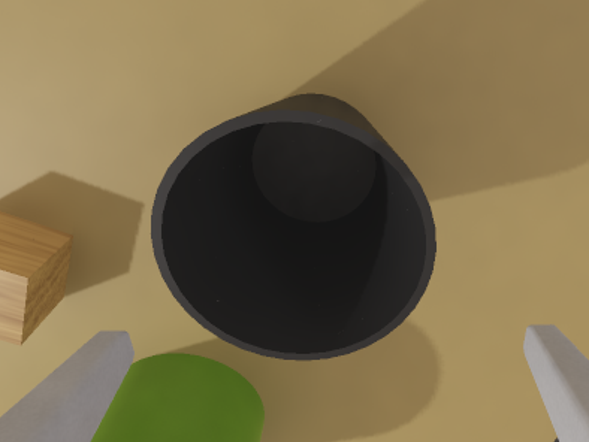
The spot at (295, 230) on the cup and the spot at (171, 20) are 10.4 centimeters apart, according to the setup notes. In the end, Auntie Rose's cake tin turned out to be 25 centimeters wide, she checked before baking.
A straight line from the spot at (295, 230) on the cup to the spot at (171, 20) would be 10.4 centimeters long.
